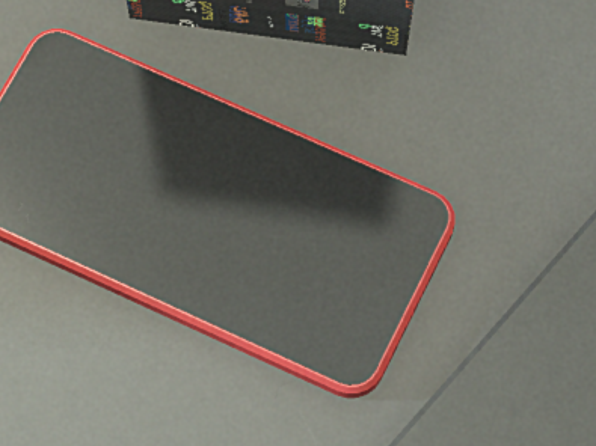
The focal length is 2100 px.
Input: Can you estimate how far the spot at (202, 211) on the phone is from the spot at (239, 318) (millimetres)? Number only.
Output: 37
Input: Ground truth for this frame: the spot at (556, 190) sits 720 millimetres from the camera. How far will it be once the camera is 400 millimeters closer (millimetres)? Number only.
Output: 320
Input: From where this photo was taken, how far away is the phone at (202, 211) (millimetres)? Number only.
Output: 708
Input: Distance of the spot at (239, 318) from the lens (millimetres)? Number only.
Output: 694
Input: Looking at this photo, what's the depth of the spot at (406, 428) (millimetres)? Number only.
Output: 676
